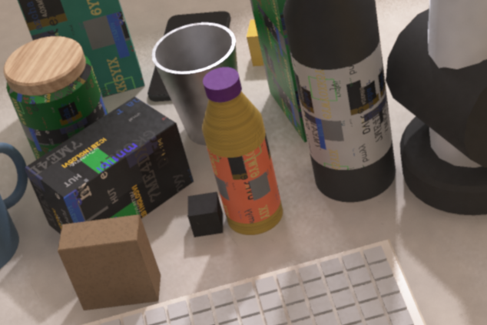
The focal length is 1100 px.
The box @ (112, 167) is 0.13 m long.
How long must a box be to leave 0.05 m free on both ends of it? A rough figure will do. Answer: 0.23 m
